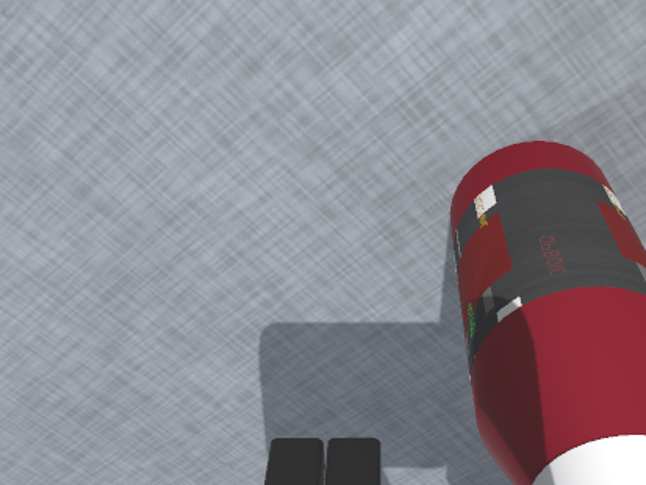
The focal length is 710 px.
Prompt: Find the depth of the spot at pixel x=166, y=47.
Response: ~17 centimetres

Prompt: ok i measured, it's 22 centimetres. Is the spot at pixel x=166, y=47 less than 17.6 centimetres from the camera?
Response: No

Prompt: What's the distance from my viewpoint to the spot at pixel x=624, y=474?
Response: ~13 centimetres

